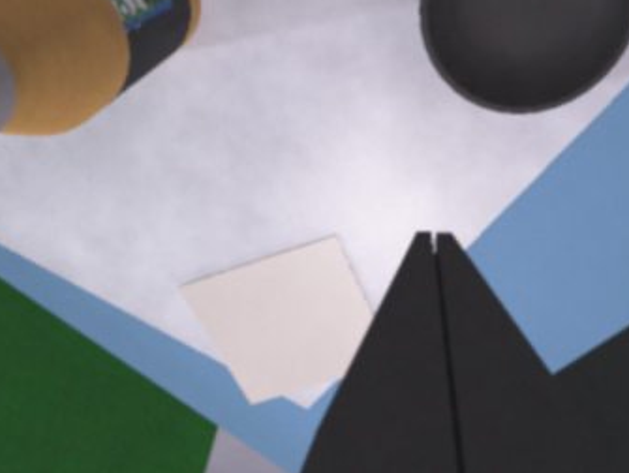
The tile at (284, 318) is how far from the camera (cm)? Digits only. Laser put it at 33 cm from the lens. 33
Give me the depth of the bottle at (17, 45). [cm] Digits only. 14.3
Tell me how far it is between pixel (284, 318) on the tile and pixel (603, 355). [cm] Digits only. 41.7
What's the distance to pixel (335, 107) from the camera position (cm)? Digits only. 26.5
